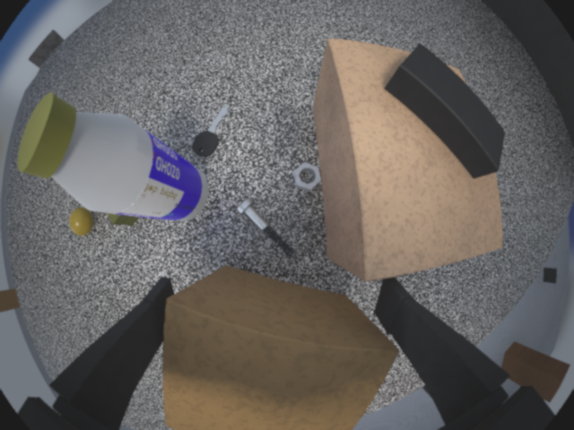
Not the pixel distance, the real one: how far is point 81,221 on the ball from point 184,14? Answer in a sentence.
The distance from point 81,221 on the ball to point 184,14 is 32.5cm.
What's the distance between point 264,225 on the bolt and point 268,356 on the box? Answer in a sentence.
The distance from point 264,225 on the bolt to point 268,356 on the box is 9.8cm.
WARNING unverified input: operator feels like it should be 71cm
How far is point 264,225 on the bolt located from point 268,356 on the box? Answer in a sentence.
From point 264,225 on the bolt to point 268,356 on the box it is 9.8cm.
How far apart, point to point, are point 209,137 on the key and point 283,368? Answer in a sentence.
Measured in 3D, the distance from point 209,137 on the key to point 283,368 is 17.7cm.
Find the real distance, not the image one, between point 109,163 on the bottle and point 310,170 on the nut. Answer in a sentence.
In the real scene, point 109,163 on the bottle and point 310,170 on the nut are separated by 13.7cm, point to point.
